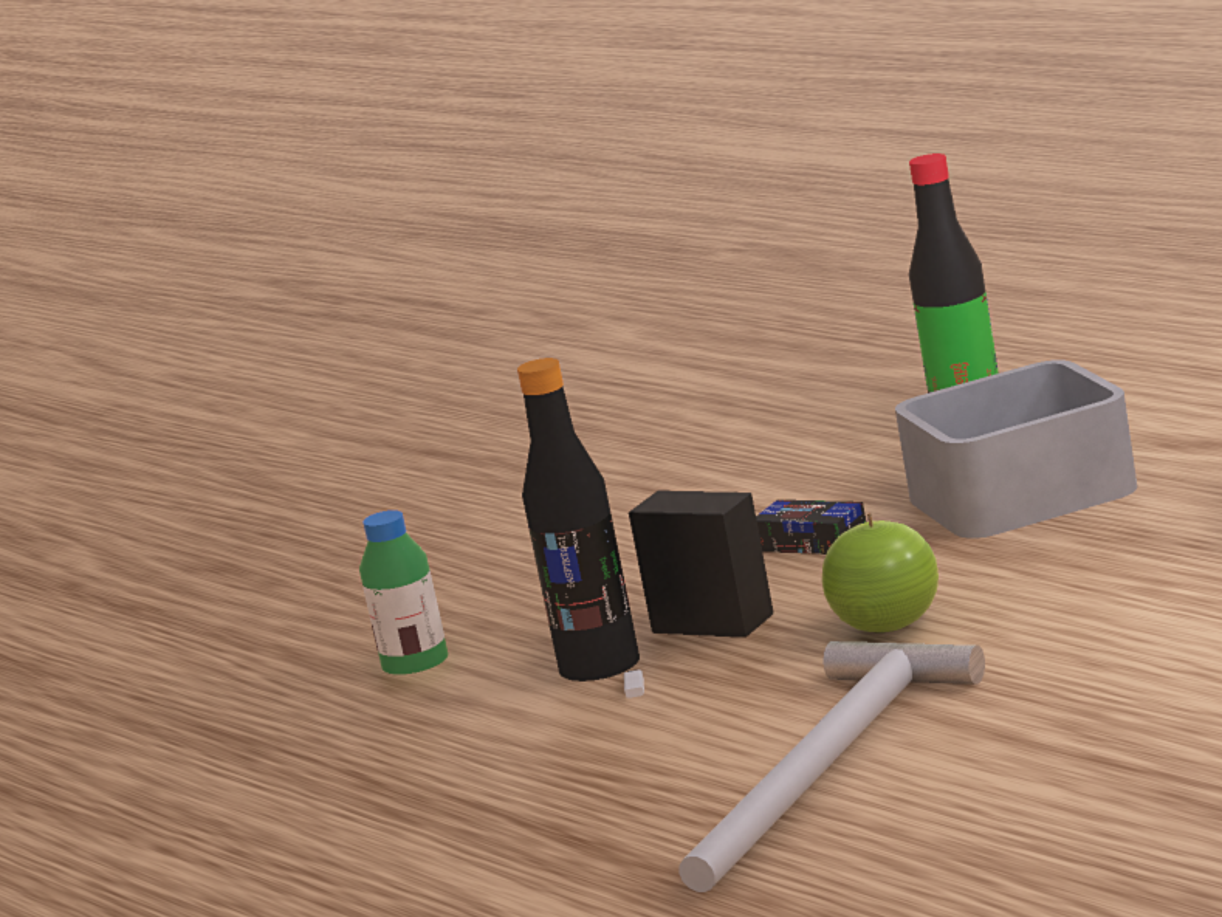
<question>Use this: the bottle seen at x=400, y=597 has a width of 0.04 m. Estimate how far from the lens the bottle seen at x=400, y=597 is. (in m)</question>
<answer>~1.98 m.</answer>
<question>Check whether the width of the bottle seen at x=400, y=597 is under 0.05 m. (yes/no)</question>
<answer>Yes.</answer>
